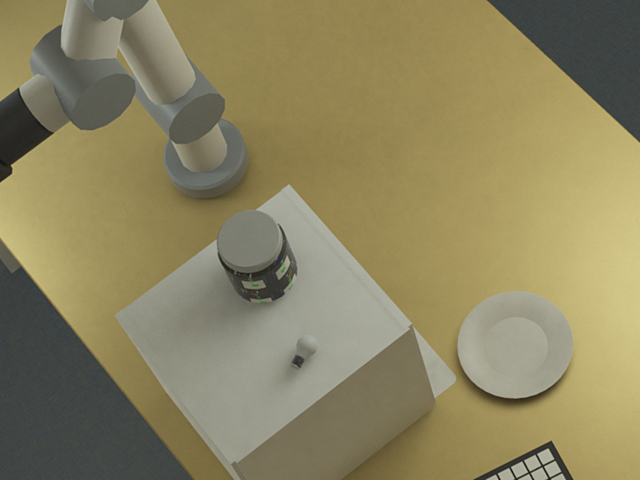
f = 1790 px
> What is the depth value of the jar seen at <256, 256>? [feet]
6.9
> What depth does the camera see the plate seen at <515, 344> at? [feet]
7.9
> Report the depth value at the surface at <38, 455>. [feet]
10.5
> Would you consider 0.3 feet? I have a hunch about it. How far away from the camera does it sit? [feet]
10.5
